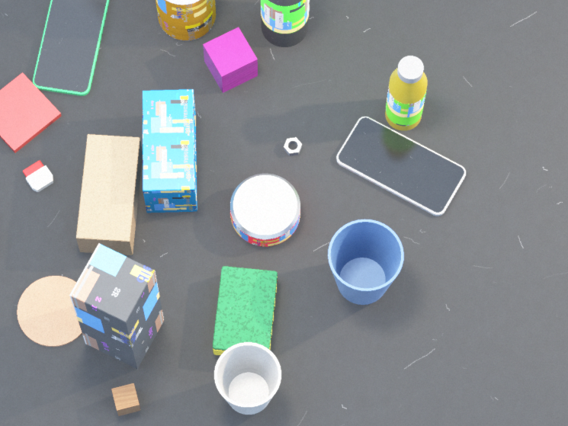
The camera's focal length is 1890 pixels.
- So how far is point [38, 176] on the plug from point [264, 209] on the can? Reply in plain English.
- It comes to 0.28 metres.
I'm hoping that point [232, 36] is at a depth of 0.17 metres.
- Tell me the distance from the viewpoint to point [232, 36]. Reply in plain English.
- The camera is 2.35 metres from point [232, 36].
